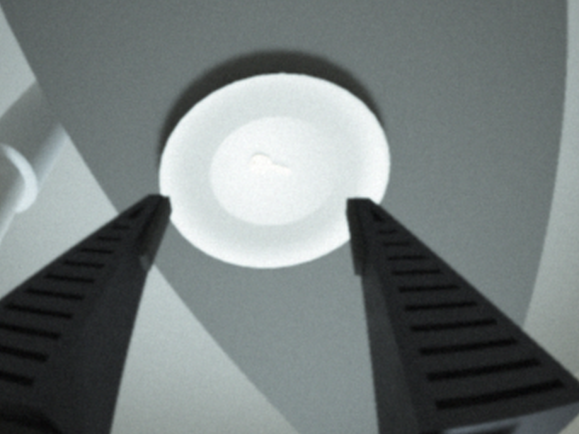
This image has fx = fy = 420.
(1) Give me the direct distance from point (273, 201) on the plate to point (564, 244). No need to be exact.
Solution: 89in.
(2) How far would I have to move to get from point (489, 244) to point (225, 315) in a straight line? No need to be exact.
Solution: 16in.
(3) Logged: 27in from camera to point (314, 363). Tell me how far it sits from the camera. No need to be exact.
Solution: 27in.
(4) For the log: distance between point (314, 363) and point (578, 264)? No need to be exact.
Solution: 91in.
